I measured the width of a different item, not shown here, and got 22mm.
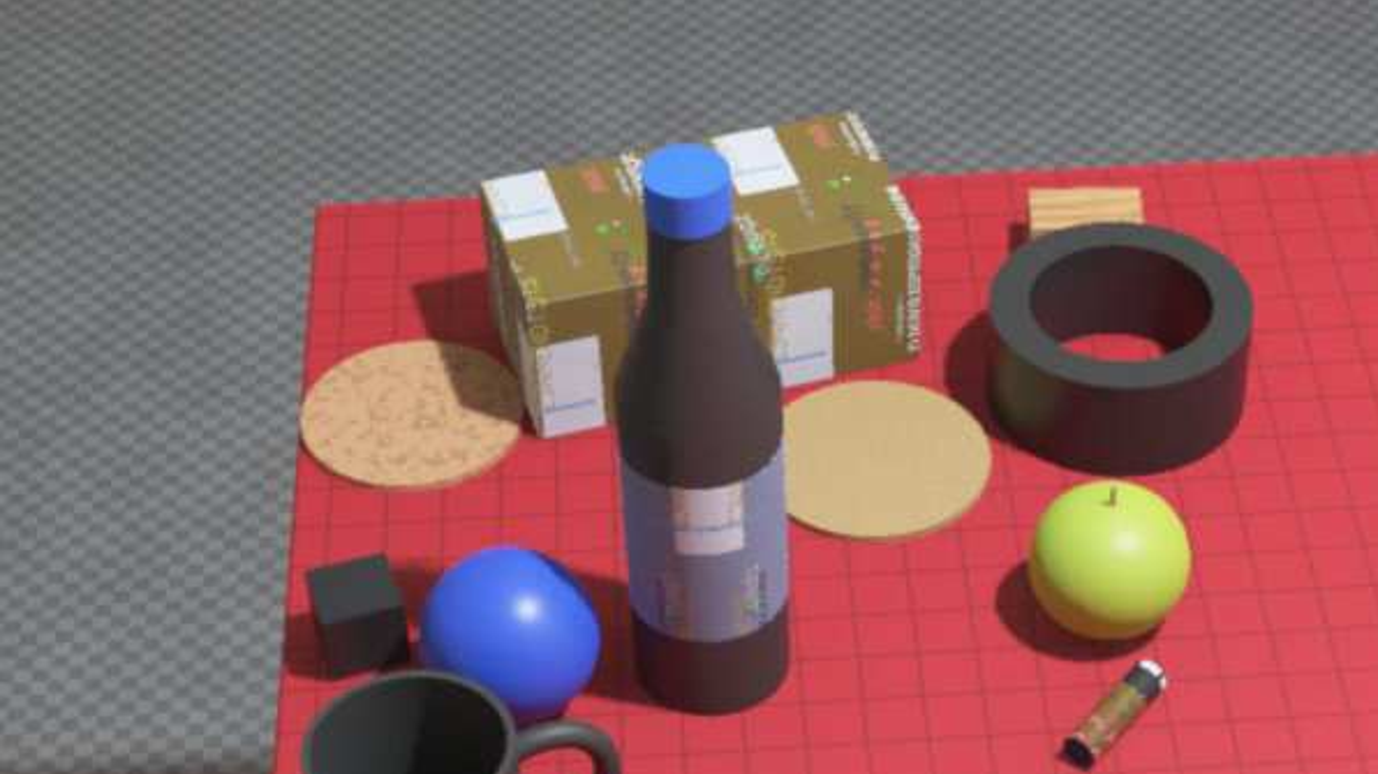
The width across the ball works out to 65mm.
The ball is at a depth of 1140mm.
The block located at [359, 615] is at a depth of 1183mm.
